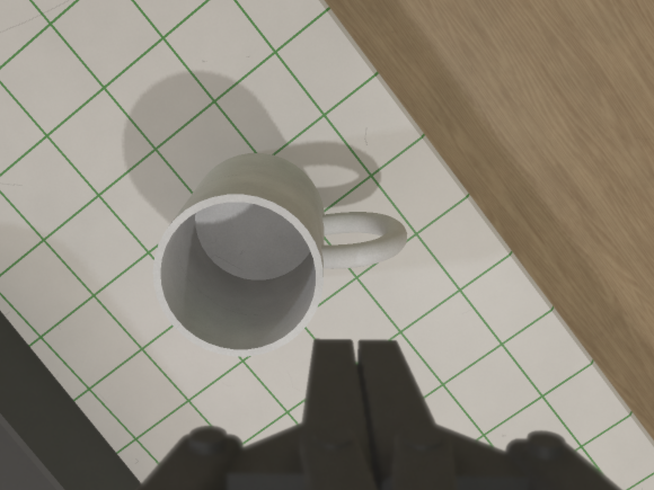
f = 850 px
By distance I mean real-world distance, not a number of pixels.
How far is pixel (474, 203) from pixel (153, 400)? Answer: 19.8 centimeters.
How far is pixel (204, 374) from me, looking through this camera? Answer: 44.7 centimeters.
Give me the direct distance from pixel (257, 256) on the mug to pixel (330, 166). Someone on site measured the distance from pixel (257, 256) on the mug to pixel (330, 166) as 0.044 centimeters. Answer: That 0.044 centimeters doesn't fit this picture. I'd estimate 5.8 centimeters.
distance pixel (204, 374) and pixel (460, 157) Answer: 64.2 centimeters.
